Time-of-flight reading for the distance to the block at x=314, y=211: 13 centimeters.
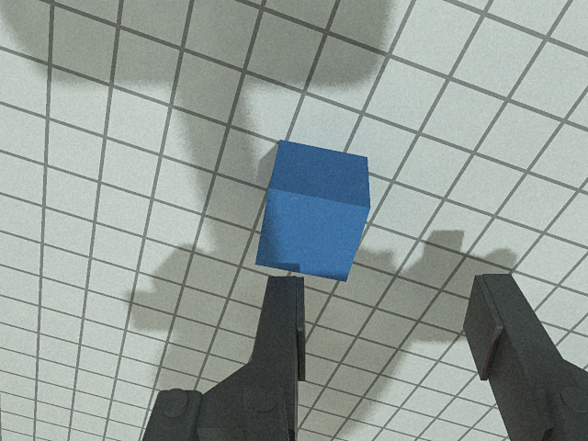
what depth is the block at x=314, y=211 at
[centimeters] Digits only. 13
